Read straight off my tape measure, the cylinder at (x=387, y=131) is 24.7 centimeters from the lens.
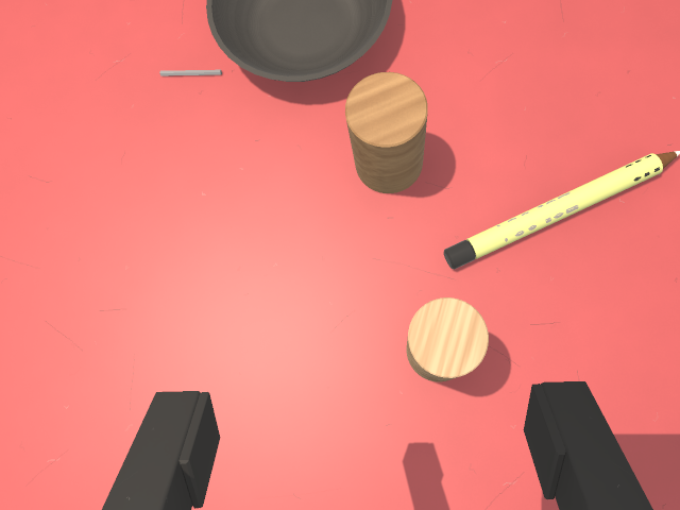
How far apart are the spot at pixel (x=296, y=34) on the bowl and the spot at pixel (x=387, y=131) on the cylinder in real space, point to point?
11.9 centimeters.
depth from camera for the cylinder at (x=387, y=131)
24.7 centimeters.
